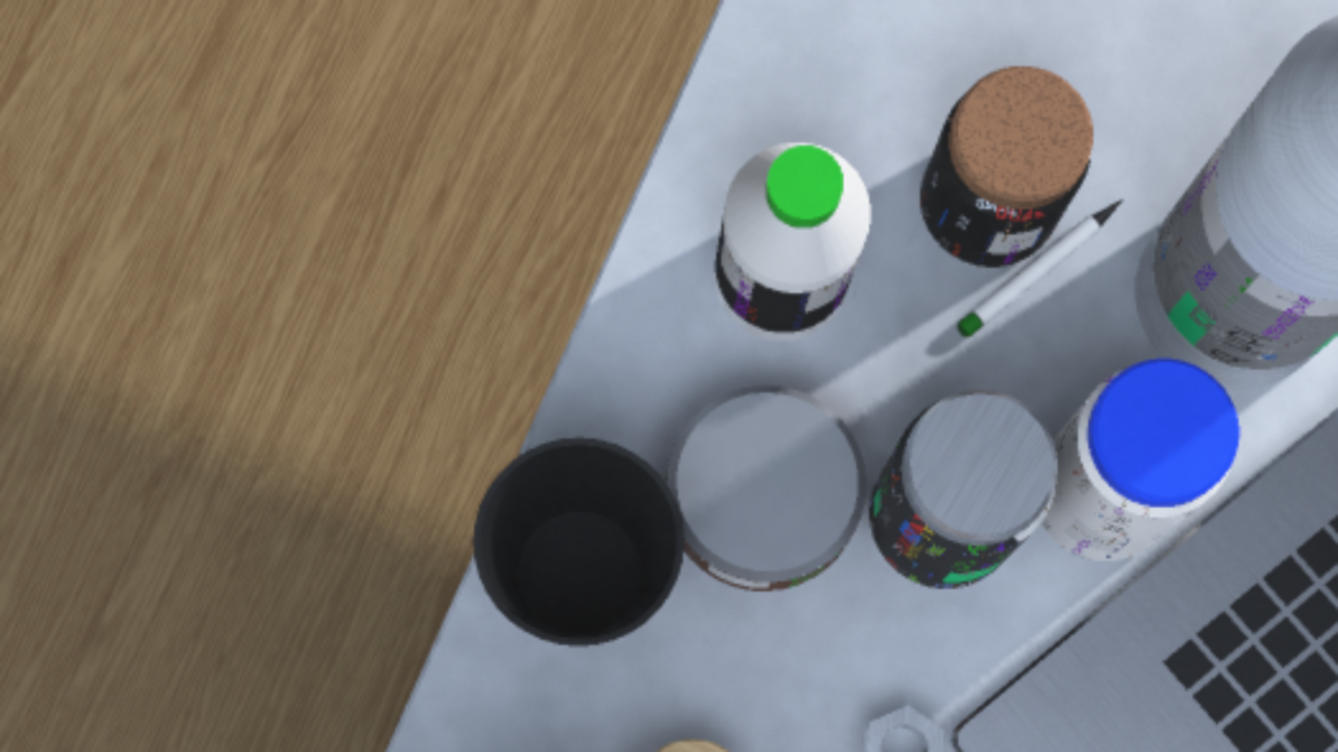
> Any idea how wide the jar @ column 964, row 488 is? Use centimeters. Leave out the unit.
6.2
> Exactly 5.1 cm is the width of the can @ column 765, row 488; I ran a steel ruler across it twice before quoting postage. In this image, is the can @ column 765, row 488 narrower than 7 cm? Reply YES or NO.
YES.
